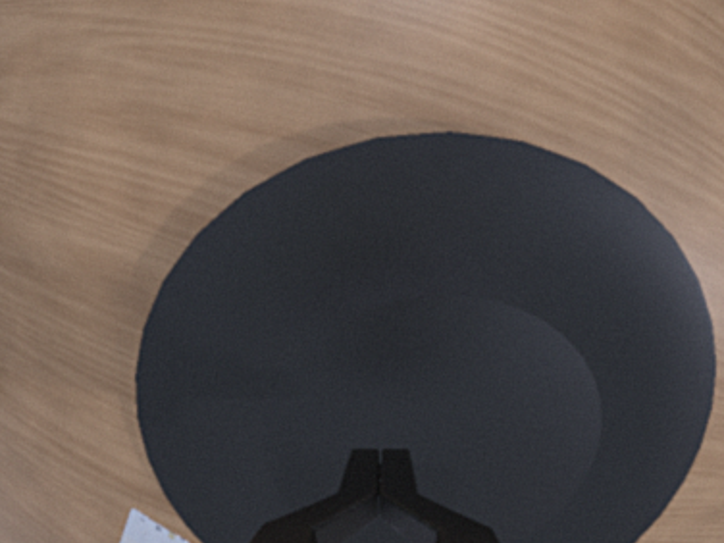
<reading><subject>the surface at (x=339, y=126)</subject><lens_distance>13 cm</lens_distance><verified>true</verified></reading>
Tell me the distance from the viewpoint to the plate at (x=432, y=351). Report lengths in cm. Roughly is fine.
~14 cm.
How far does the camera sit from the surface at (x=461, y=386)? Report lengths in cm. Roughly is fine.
~14 cm.
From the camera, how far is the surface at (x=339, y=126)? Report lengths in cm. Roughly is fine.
13 cm.
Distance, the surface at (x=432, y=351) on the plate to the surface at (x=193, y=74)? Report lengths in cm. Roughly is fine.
~13 cm.
